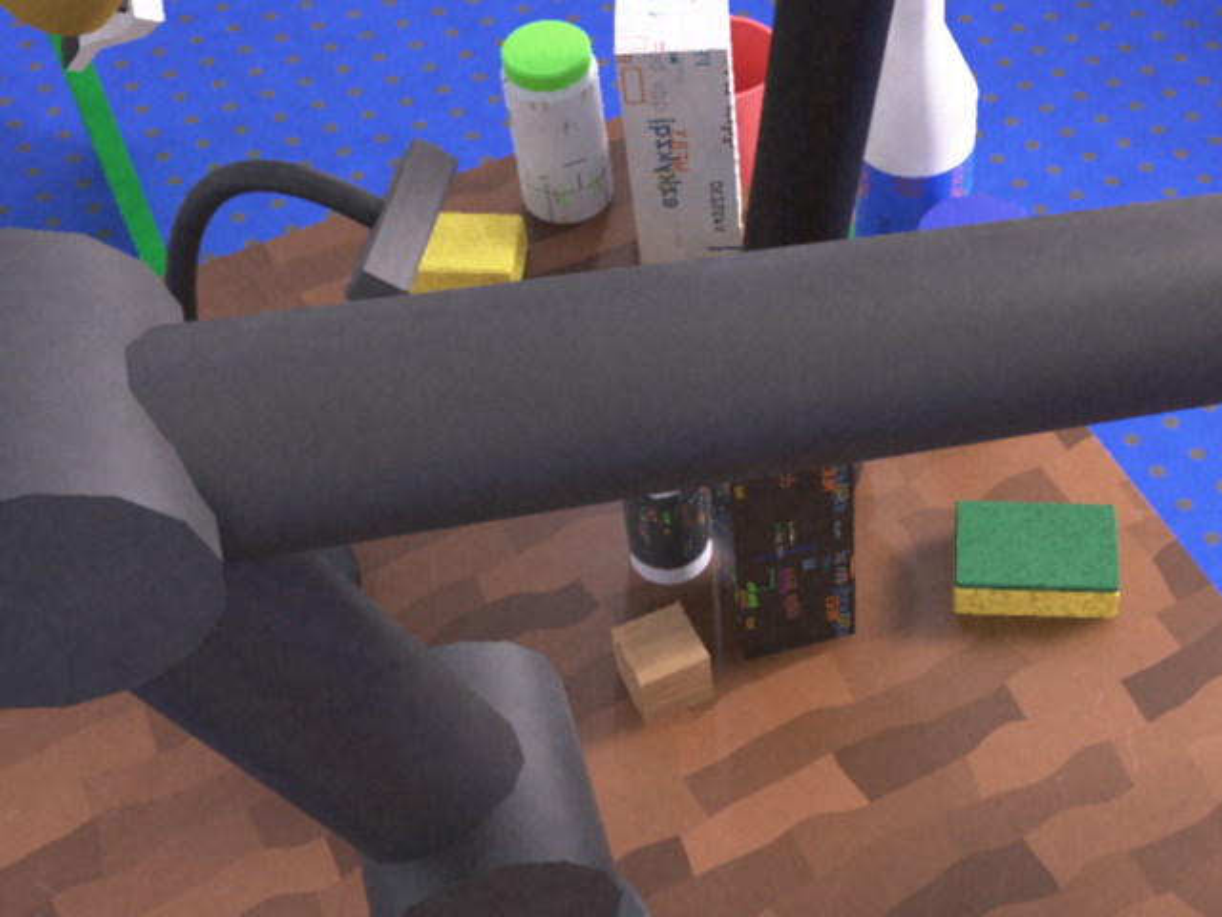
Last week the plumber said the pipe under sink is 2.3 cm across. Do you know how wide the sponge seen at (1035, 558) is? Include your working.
Distance from the camera ≈ 118.0 cm
Endpoints: (955, 556), (1118, 561)
Size in the image = √((1118 − 955)² + (561 − 556)²) = 163 px
Focal length ≈ 1970 px
Real size = distance from the camera × size in the image ÷ focal length = 118.0 × 163 ÷ 1970 = 9.8 cm
